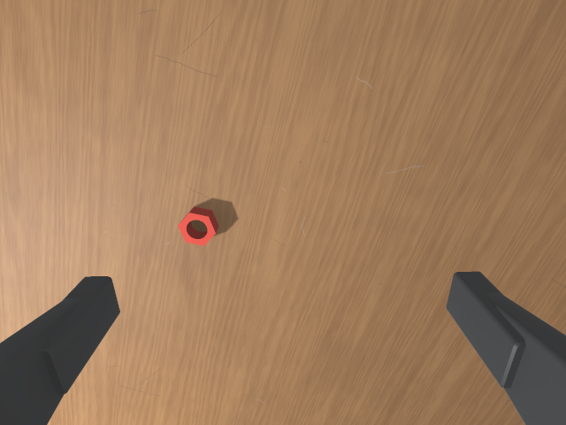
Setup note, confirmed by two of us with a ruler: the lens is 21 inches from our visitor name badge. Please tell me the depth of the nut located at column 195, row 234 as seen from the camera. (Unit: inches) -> 10.5 inches
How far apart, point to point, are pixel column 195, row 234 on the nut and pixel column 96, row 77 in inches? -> 5.1 inches
